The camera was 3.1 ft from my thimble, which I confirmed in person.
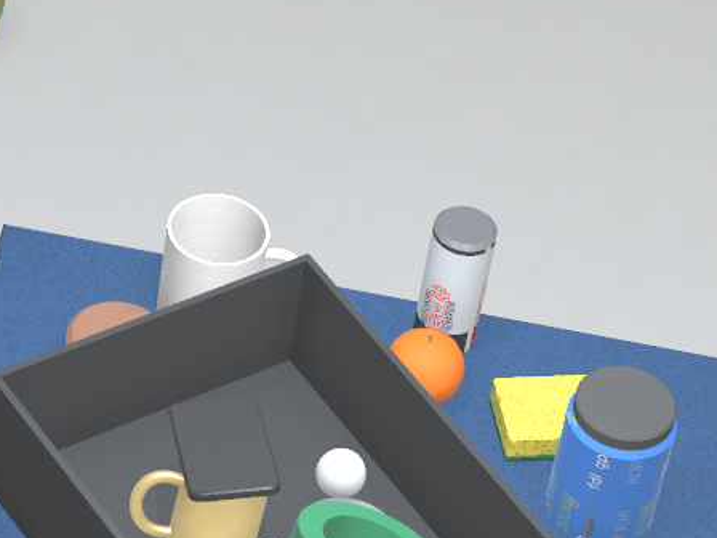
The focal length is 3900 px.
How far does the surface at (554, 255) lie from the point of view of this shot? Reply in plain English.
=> It's 14.7 ft away.
